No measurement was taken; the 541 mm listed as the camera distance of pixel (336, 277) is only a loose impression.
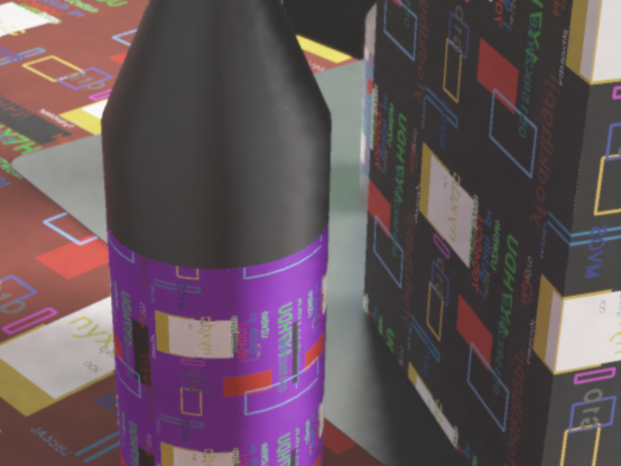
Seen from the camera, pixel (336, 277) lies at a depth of 729 mm.
